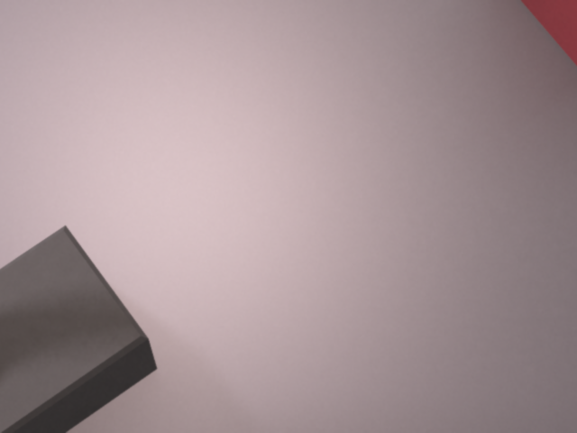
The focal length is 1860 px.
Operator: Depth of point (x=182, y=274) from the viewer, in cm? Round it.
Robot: About 75 centimetres.
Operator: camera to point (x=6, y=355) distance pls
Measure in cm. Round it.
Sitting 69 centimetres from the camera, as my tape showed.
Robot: The stated value is 69 centimetres.
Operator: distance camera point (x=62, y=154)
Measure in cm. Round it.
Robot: 77 centimetres from the camera.
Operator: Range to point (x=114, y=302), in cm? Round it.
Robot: The depth is 70 centimetres.
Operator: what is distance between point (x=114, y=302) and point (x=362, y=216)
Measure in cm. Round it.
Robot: Straight line: 12 centimetres.
